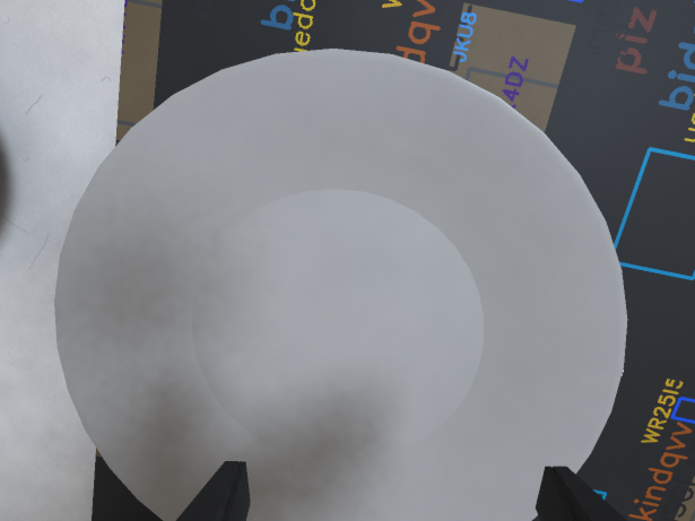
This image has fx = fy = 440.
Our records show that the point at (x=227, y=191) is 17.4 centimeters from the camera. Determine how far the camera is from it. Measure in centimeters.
17.4
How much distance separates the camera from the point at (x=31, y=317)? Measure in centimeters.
20.3
